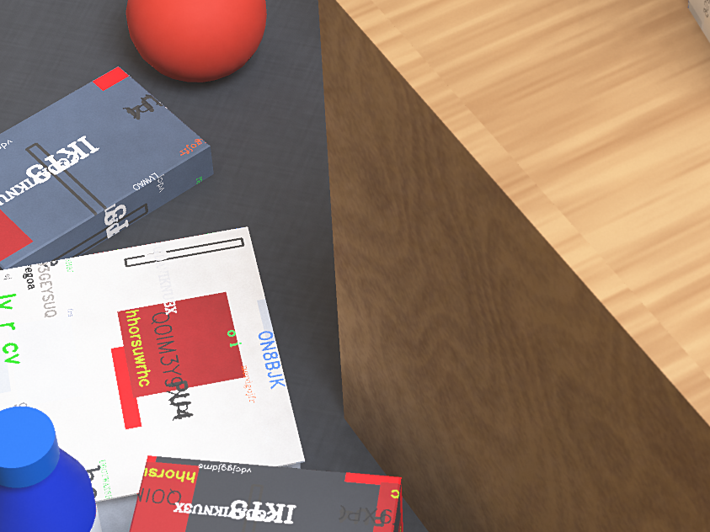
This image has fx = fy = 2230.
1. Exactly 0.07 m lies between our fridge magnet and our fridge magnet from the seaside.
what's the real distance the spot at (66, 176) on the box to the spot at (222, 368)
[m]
Approx. 0.16 m
